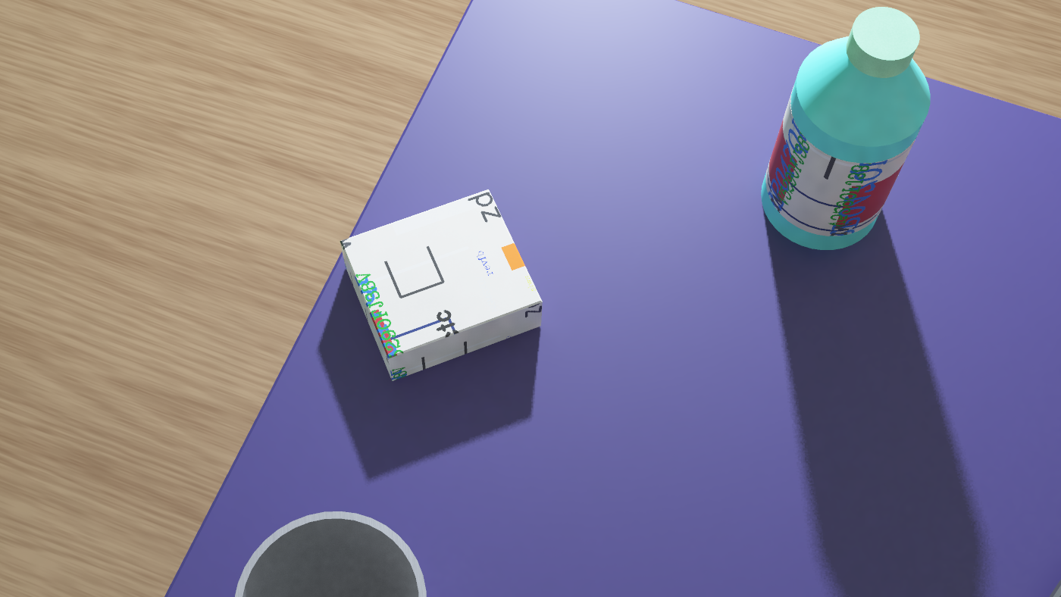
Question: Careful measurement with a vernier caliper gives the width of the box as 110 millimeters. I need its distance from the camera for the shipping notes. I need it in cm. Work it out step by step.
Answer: Actual size = 11.0 cm, as given
Endpoints: (364, 311), (519, 254)
Size in the image = sqrt((519 - 364)^2 + (311 - 254)^2) = 165 px
Focal length: about 1350 px
Depth = focal length * actual size / size in the image = 1350 * 11.0 / 165 = 90.0 cm
